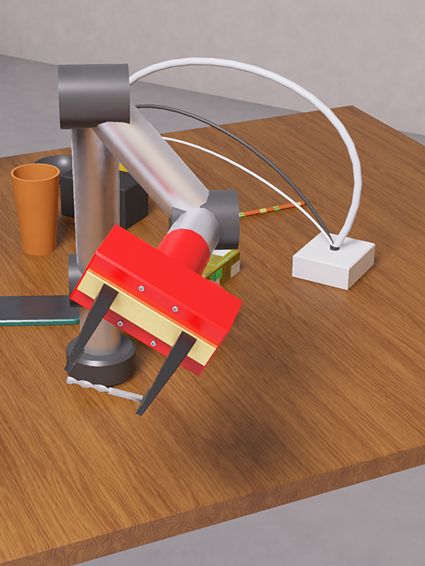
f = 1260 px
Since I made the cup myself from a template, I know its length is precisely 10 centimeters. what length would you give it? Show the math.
True size ~ 10.0 cm (as stated)
No estimate is needed, so the answer is 10.0 cm.
